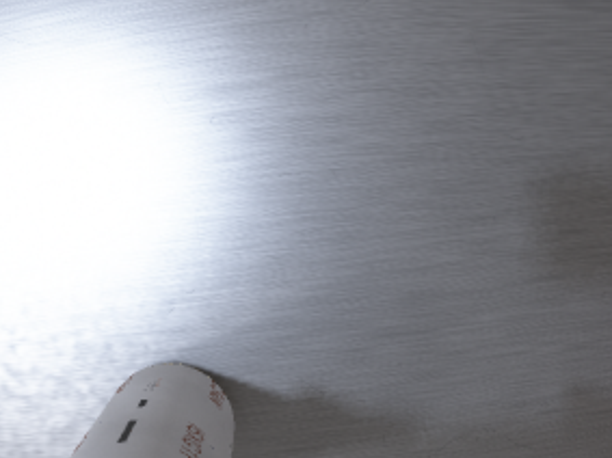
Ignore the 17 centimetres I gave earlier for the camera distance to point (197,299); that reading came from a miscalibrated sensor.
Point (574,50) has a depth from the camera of 28.7 centimetres.
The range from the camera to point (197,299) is 28.3 centimetres.
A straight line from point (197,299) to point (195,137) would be 6.5 centimetres long.
